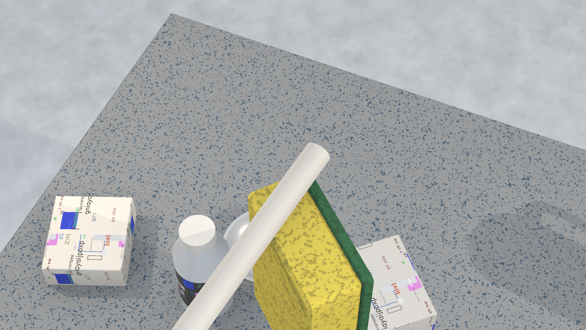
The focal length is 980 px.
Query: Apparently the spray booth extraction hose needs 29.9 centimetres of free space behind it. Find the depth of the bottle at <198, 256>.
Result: approx. 80.4 centimetres
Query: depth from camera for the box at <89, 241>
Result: approx. 88.9 centimetres
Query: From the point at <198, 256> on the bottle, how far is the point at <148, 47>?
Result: approx. 34 centimetres
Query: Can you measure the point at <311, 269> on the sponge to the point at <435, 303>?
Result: approx. 44.4 centimetres
